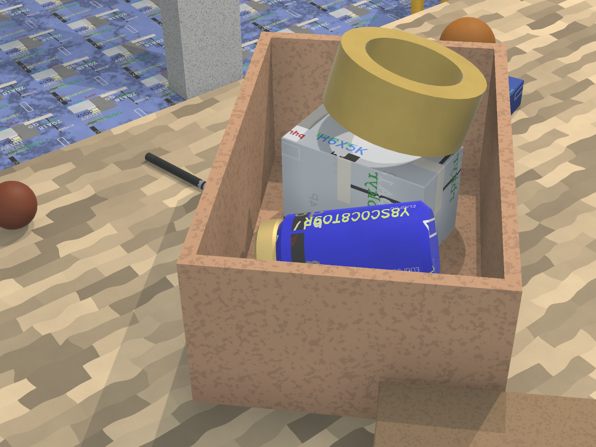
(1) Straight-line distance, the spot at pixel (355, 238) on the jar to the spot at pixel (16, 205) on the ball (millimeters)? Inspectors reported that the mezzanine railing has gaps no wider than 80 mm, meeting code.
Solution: 295
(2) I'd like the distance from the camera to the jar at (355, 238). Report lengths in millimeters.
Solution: 630
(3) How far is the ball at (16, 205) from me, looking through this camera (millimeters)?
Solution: 766
